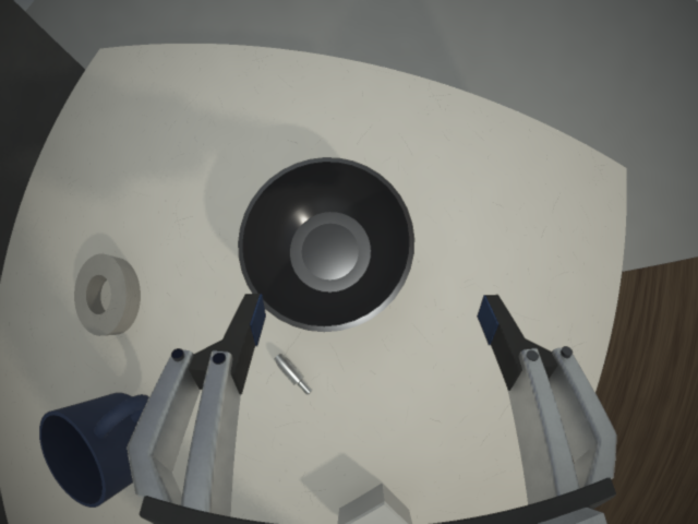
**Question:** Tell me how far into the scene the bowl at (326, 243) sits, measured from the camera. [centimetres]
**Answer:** 21.9 cm

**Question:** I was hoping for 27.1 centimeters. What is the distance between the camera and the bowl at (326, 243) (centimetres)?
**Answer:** 21.9 cm

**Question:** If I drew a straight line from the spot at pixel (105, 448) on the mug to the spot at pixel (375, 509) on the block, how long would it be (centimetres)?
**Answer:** 18.2 cm

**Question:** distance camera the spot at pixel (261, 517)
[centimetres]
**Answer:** 19.4 cm

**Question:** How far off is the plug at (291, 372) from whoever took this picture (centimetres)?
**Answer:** 20.2 cm

